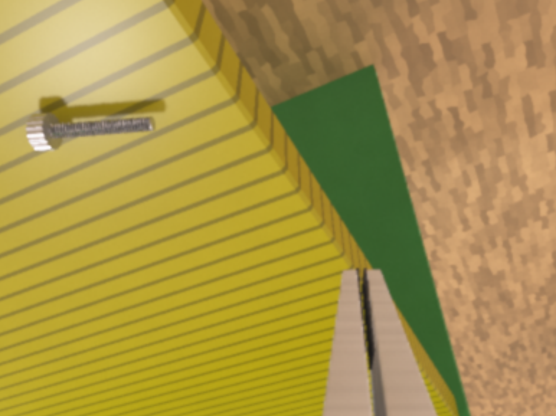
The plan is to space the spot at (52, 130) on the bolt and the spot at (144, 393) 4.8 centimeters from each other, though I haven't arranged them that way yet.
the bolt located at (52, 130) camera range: 18.8 centimeters
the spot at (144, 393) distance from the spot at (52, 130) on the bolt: 26.8 centimeters
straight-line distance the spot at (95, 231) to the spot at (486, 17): 87.3 centimeters
